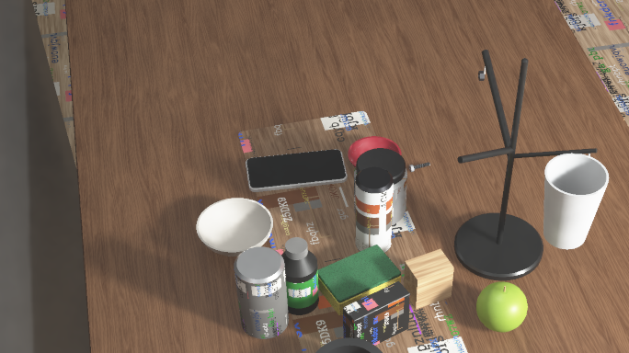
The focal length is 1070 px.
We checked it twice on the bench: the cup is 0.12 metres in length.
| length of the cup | 0.12 metres |
